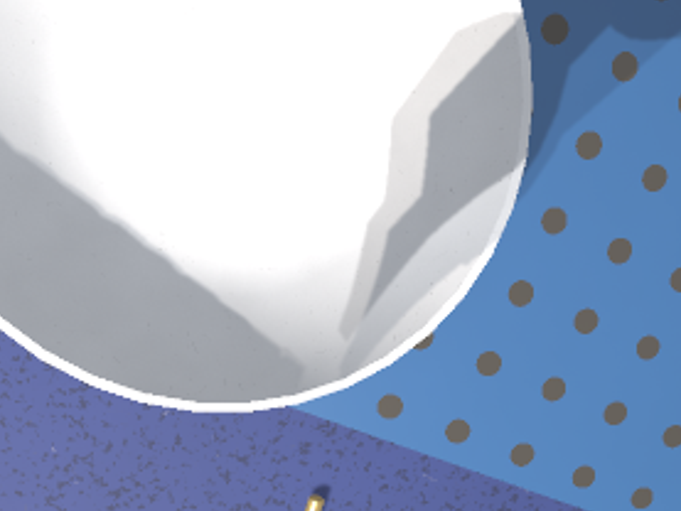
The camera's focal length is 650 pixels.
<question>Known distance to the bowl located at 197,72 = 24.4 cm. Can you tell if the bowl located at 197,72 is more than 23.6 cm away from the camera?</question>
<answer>yep</answer>
